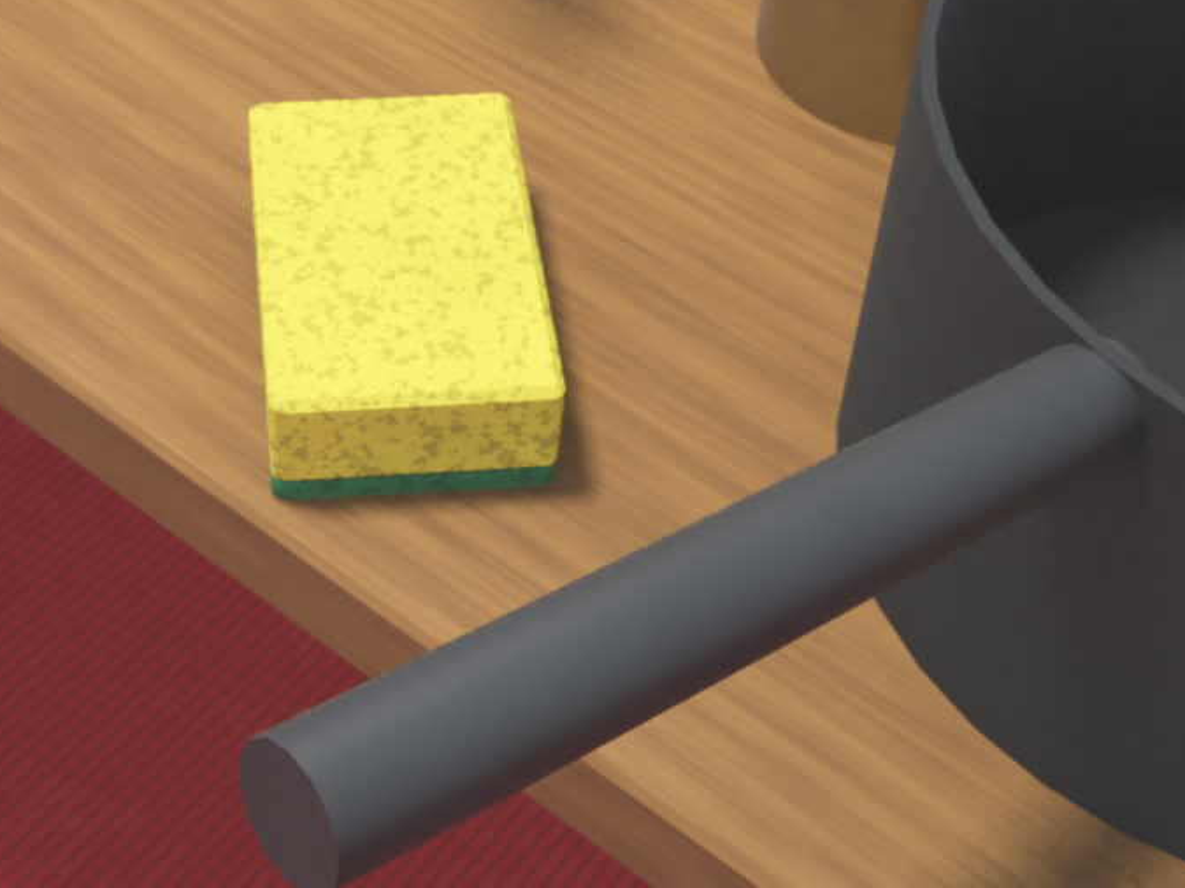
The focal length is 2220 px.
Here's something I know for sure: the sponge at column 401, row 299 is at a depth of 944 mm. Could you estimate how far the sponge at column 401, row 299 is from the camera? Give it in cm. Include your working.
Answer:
Depth = 94.4 cm (your figure)
So the depth is 94.4 cm.
